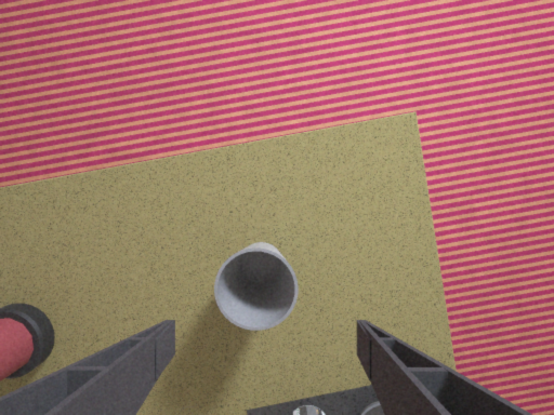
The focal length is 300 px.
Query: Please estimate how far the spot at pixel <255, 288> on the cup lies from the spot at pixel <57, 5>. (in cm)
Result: 159.8 cm.
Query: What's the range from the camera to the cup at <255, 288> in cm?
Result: 37.2 cm.
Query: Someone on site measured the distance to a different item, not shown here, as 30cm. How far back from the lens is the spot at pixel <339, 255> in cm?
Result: 39 cm.
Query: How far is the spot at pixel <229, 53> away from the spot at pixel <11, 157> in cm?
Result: 105.3 cm.
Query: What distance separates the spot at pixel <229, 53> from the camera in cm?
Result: 128.9 cm.
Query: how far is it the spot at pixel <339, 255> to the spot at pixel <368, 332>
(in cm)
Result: 27.9 cm.
